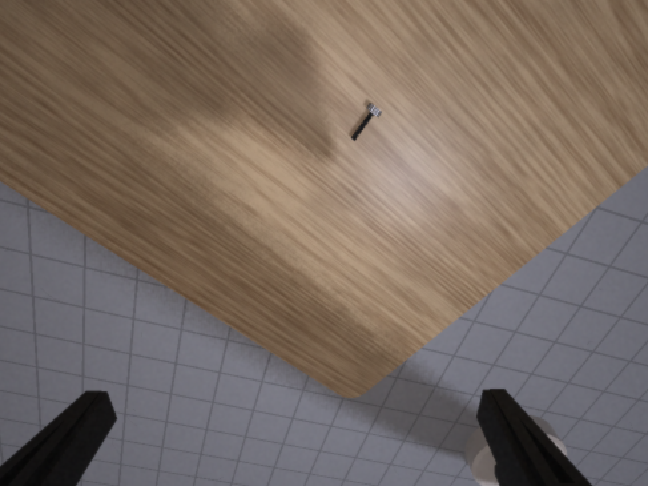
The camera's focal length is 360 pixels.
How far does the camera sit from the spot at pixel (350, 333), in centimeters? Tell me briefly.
The spot at pixel (350, 333) sits about 29.4 cm away.
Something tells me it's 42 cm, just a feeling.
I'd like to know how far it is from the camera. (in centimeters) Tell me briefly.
It's roughly 29.4 cm from the lens.
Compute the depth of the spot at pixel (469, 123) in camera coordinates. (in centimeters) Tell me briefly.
22.4 cm.
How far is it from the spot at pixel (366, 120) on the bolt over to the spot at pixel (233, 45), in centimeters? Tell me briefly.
Just about 8.8 cm.
